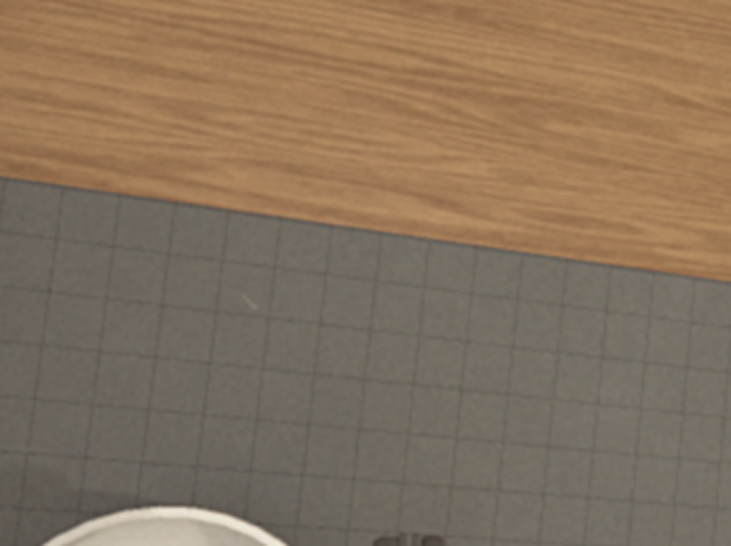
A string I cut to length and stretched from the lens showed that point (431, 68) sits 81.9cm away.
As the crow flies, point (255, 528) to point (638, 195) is 82.1cm.
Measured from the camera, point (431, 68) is 81.9cm away.
